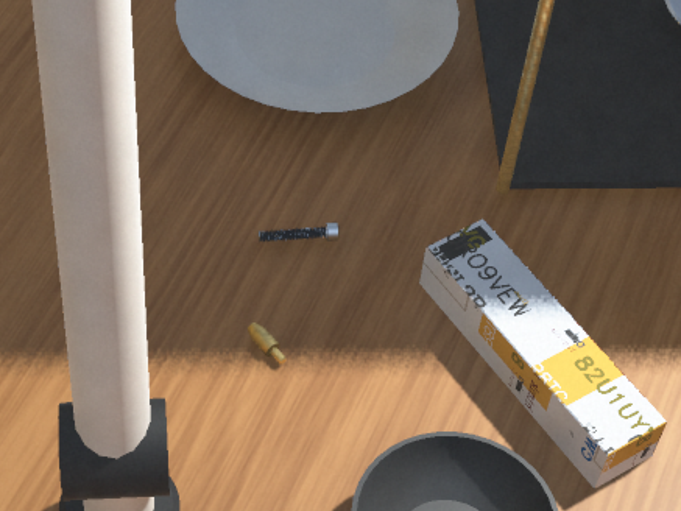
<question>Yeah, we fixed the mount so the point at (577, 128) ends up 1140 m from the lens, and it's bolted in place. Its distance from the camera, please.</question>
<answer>1140 m can't be right. It looks like about 1140 millimetres.</answer>
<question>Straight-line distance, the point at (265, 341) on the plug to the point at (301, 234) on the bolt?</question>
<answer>92 millimetres.</answer>
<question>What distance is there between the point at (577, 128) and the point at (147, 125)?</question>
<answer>299 millimetres.</answer>
